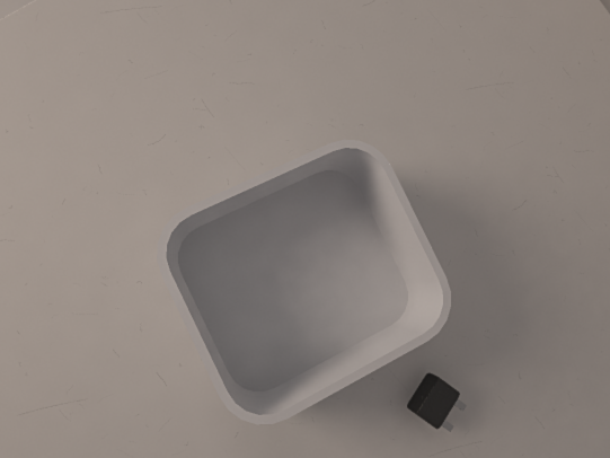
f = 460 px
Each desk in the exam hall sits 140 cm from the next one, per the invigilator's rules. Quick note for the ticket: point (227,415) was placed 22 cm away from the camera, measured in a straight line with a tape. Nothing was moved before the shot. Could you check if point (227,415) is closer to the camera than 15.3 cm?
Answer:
no
